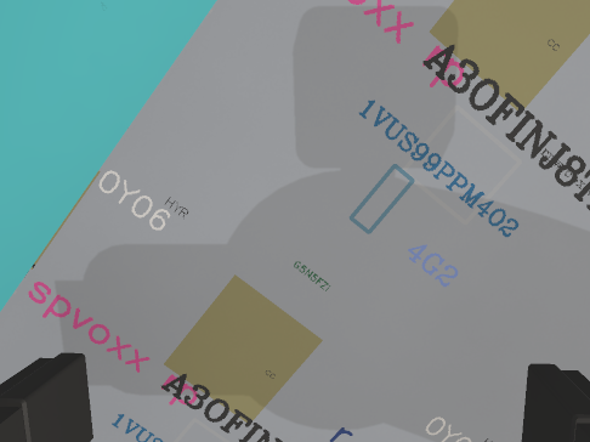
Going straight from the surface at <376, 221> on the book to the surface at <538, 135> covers 5.1 cm.
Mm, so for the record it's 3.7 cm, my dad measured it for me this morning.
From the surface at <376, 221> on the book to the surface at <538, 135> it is 3.7 cm.
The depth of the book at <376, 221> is 8.3 cm.
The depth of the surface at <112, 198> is 8.7 cm.
